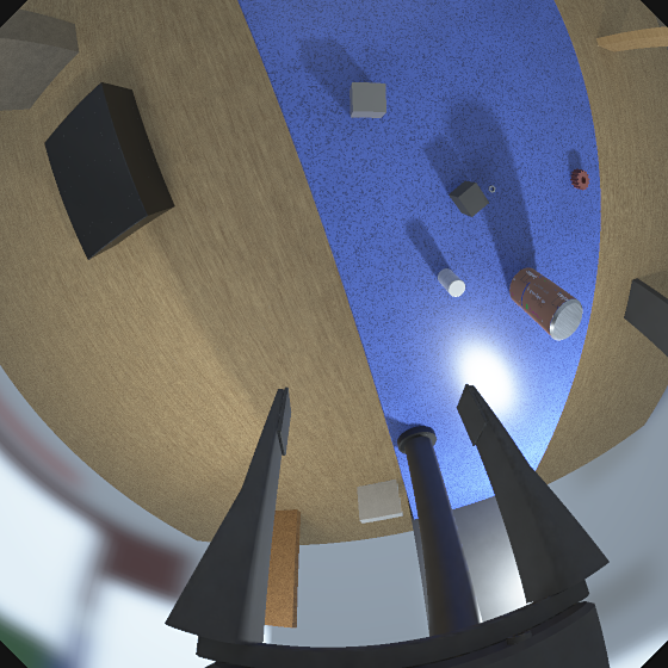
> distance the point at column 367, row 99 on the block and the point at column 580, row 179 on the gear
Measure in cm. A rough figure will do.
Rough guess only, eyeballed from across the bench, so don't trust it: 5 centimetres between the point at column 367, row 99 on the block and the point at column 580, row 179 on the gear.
35
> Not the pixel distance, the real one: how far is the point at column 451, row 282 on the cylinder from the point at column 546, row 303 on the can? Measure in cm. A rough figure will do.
14
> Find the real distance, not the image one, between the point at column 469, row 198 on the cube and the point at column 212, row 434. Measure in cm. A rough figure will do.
227
